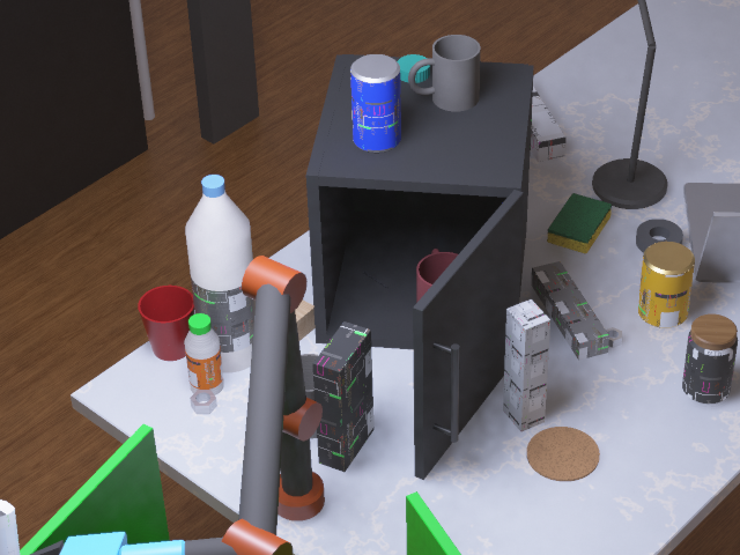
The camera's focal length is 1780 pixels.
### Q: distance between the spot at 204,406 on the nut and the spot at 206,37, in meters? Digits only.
1.57

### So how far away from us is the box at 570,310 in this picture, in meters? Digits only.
2.58

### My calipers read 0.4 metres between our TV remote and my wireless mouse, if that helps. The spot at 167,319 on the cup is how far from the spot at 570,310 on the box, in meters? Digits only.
0.59

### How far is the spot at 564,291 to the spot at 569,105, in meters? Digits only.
0.52

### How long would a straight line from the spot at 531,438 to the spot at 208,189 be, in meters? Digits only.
0.55

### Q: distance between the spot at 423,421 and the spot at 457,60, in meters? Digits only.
0.5

